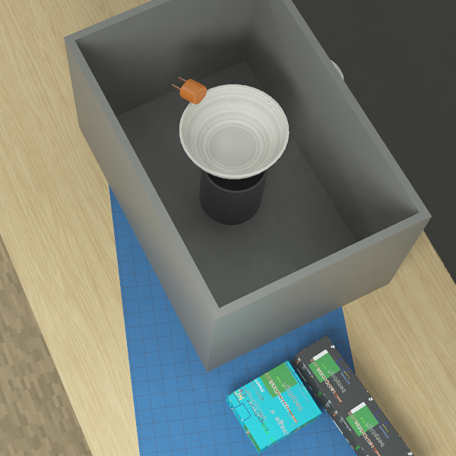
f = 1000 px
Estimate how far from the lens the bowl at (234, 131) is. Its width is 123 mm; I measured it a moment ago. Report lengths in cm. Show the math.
True size: about 12.3 cm (as stated)
Edge pixels: (194, 161), (275, 101)
Size in pixels = sqrt((275 - 194)^2 + (161 - 101)^2) = 101 px
Distance = focal length * true size / size in pixels = 1000 * 12.3 / 101 = 121.8 cm
